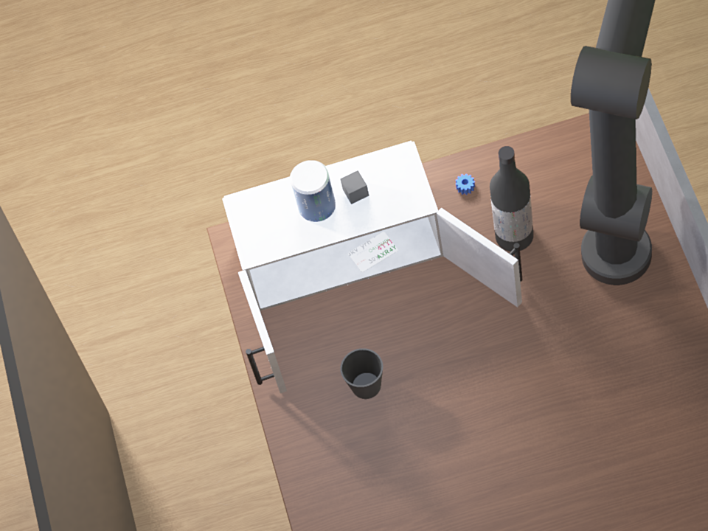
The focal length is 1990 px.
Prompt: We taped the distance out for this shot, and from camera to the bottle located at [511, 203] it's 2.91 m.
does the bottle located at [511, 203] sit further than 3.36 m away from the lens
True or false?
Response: False.

